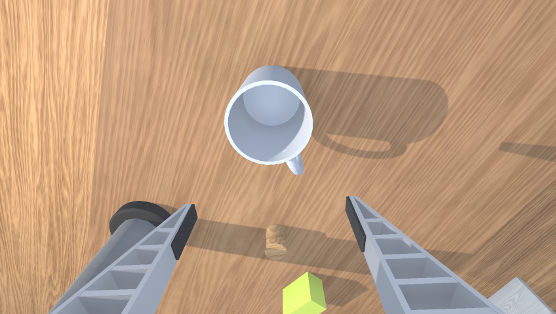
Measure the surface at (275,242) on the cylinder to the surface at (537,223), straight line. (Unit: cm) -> 198.4 centimeters
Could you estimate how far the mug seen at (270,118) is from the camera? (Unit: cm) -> 29.4 centimeters
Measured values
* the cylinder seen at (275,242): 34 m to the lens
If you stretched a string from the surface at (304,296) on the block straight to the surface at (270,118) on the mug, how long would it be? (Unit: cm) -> 28.8 centimeters
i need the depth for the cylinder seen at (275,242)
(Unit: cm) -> I think there's been a mix-up: it looks like 34 centimeters, not 34 m.
